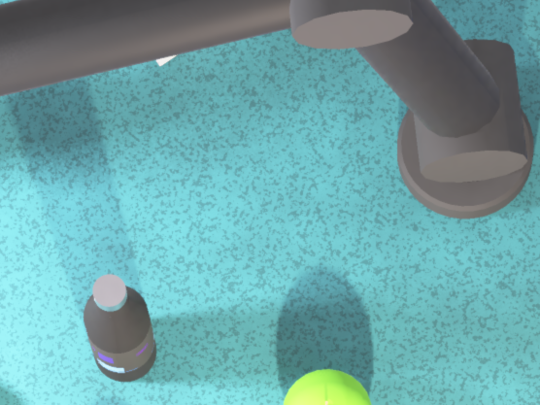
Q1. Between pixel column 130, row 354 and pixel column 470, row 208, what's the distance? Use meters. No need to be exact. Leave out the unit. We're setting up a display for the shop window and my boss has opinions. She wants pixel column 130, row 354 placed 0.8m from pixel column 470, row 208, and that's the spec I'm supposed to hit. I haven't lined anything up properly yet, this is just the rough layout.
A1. 0.4

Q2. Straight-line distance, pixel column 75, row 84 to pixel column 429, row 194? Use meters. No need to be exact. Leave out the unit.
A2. 0.4

